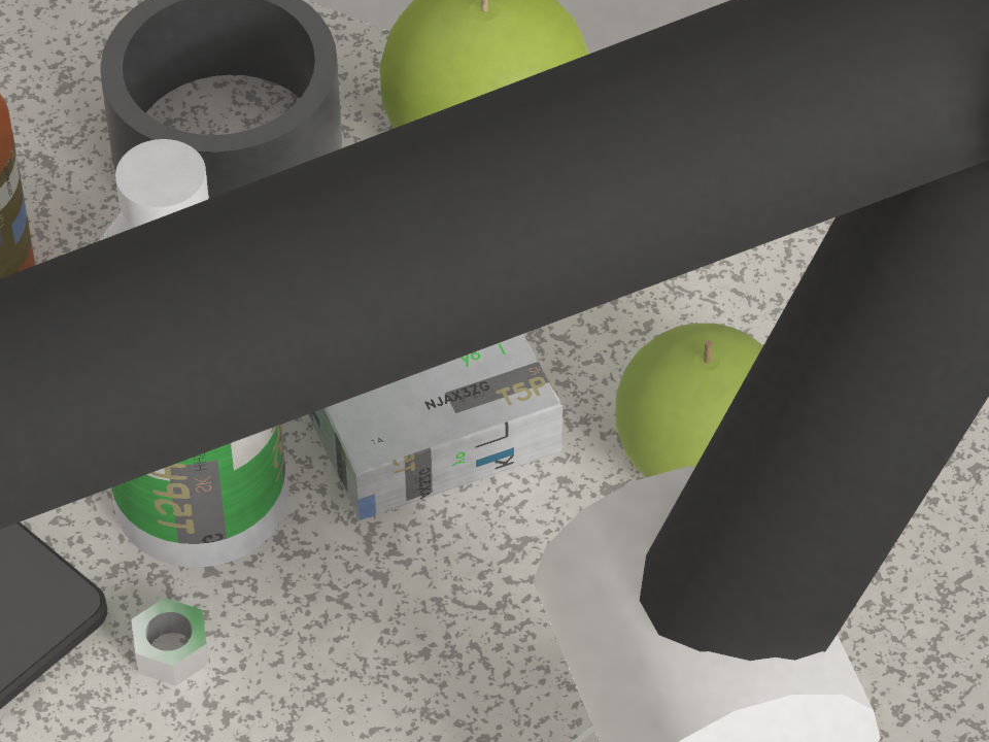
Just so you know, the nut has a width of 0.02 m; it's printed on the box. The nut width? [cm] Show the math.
Actual size ≈ 2.0 cm (your figure)
There's nothing to calculate: the width is 2.0 cm.
